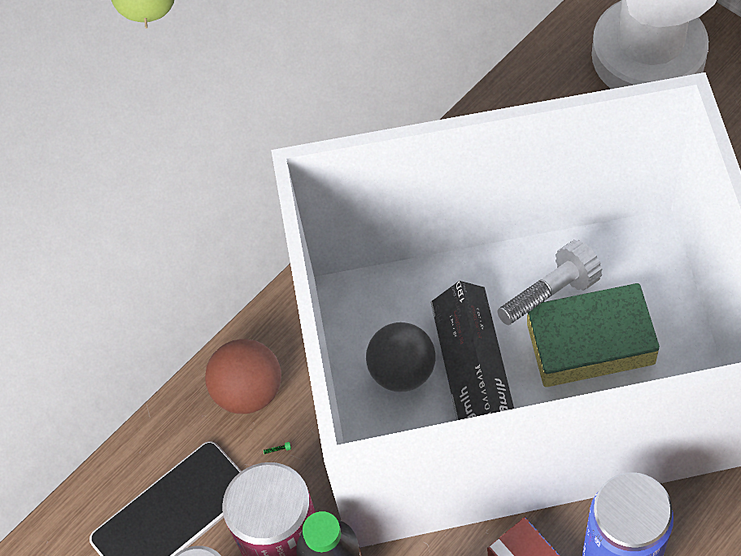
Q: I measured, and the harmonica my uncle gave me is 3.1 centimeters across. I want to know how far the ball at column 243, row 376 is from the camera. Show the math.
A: True size ≈ 6.9 cm
Edge pixels: (216, 403), (269, 350)
Size in pixels = √((269 − 216)² + (403 − 350)²) = 75 px
Focal length ≈ 1420 px
Distance = focal length × true size / size in pixels = 1420 × 6.9 / 75 = 130.6 cm
